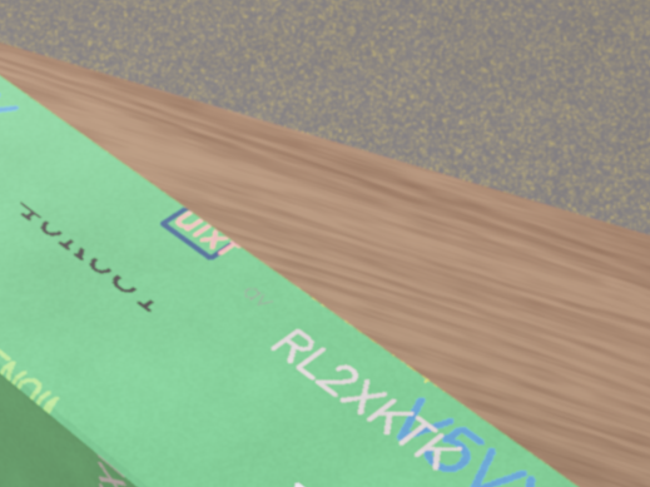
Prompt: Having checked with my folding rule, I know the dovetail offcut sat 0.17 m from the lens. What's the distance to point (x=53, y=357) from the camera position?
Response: About 0.317 m from the camera.

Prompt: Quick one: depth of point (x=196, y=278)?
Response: Its depth is about 0.331 m.

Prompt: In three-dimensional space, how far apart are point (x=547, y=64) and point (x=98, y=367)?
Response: Roughly 1.46 m.

